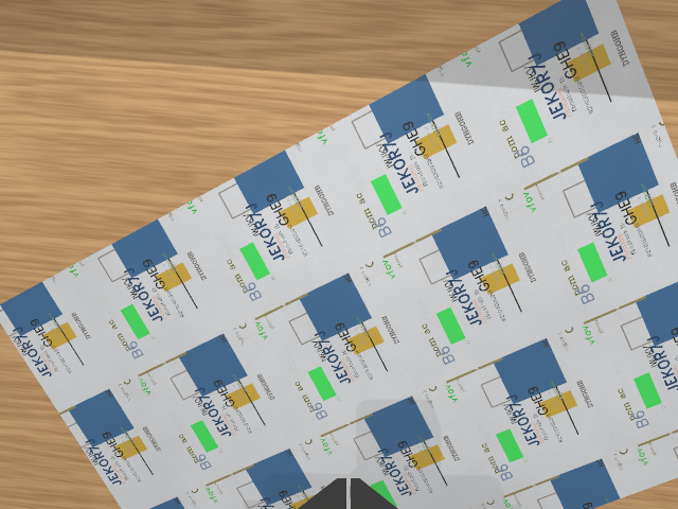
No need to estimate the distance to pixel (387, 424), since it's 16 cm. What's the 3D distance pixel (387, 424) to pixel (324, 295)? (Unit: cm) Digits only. 5.2
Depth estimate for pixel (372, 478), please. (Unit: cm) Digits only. 16.5
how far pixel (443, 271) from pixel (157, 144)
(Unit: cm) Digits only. 10.2
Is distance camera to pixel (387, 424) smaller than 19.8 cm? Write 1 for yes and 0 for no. 1
